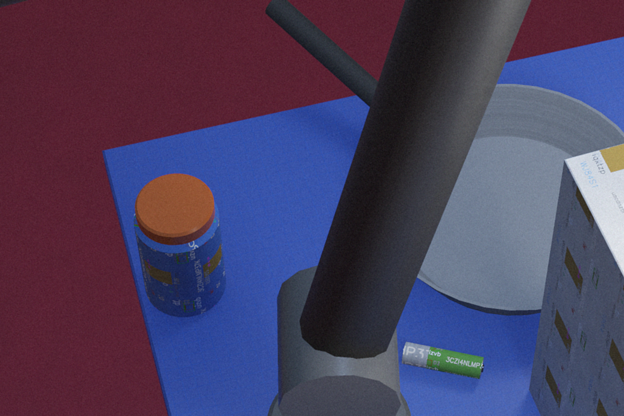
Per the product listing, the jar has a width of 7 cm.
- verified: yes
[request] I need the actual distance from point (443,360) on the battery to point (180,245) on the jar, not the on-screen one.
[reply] 25 cm.
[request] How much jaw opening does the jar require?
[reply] 7 cm.
